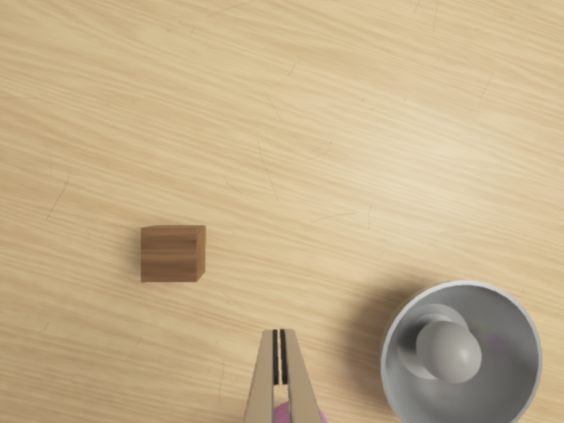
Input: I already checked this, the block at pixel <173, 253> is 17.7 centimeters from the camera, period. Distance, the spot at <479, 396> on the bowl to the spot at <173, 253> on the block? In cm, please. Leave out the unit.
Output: 21.1
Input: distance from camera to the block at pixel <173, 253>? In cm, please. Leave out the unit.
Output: 17.7
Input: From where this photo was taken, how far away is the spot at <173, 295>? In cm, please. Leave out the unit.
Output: 20.7
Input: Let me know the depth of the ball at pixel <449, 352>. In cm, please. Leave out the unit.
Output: 18.3
